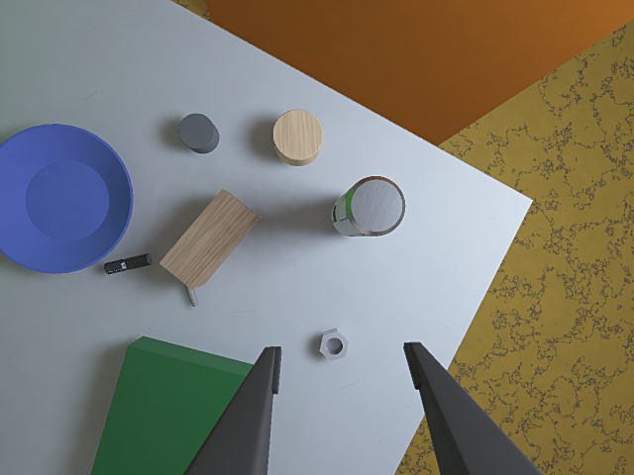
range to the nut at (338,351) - 0.416 m
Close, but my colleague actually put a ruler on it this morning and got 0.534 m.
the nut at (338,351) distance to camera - 0.534 m
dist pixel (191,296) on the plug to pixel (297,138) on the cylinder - 0.288 m
